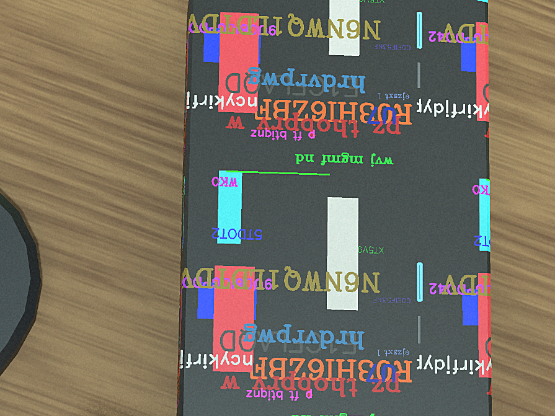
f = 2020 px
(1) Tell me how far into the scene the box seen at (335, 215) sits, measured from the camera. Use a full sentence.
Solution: Along the camera's viewing axis, the box seen at (335, 215) is 42.2 cm out.
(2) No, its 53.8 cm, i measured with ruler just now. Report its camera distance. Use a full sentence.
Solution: Seen from the camera, the box seen at (335, 215) lies at a depth of 53.8 cm.
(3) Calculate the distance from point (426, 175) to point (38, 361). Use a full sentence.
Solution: As the crow flies, point (426, 175) to point (38, 361) is 11.9 cm.
